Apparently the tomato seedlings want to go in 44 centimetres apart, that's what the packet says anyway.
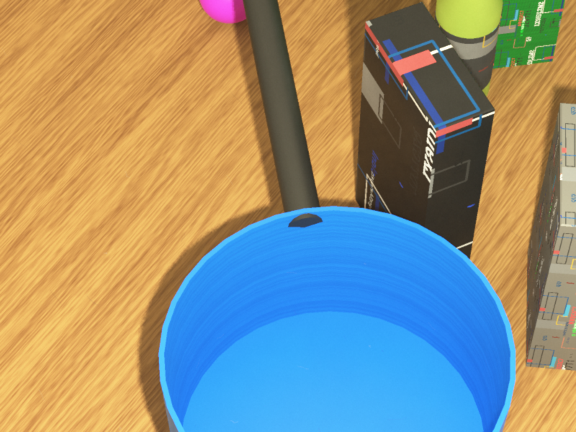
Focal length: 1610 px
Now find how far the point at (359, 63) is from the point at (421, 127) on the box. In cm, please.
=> About 25.4 centimetres.
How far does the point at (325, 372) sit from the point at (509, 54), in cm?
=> Close to 28.7 centimetres.
